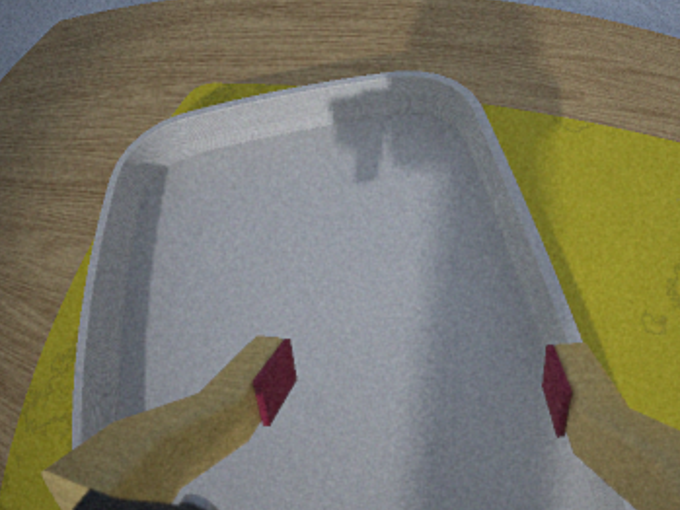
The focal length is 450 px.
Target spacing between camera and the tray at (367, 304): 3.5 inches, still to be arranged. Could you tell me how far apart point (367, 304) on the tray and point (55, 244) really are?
7.6 inches
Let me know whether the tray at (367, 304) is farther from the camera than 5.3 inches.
Yep
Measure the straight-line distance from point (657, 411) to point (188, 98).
12.6 inches
